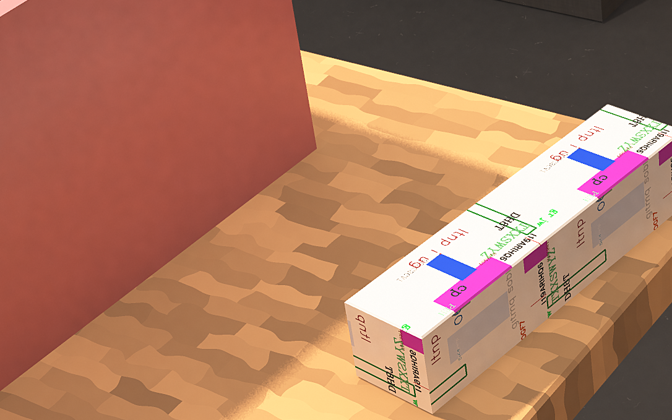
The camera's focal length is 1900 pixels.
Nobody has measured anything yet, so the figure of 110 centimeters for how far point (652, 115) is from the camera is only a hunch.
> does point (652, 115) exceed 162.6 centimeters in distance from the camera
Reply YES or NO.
YES.
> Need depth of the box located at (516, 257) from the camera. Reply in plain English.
The distance between the lens and the box located at (516, 257) is 83.6 centimeters.
